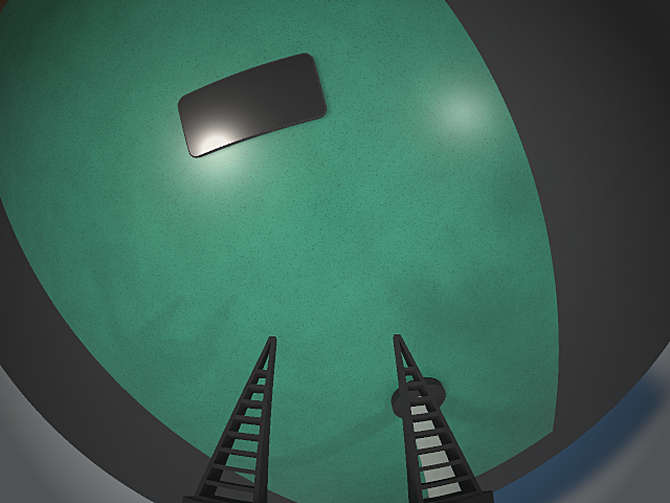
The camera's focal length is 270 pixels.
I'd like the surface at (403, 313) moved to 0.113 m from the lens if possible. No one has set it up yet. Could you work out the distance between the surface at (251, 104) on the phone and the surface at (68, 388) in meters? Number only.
2.653
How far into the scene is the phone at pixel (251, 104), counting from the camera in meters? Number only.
0.238
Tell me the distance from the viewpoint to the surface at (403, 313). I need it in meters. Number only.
0.336
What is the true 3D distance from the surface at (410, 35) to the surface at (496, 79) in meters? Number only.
0.855
